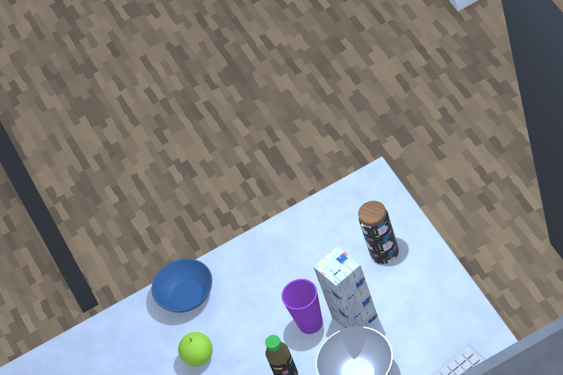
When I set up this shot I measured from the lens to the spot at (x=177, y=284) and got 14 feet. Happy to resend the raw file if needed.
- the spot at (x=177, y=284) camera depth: 14 feet.
